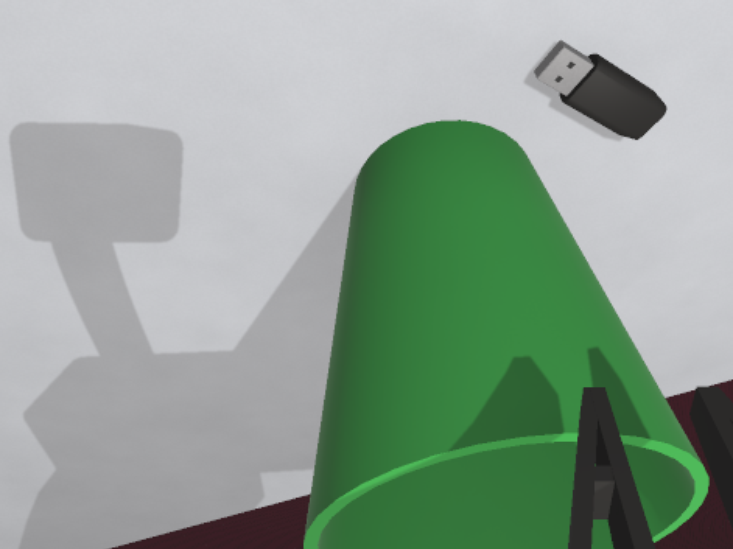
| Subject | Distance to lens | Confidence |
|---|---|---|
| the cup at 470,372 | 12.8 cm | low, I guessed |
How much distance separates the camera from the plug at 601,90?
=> 17.6 cm
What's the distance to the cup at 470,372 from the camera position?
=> 12.2 cm
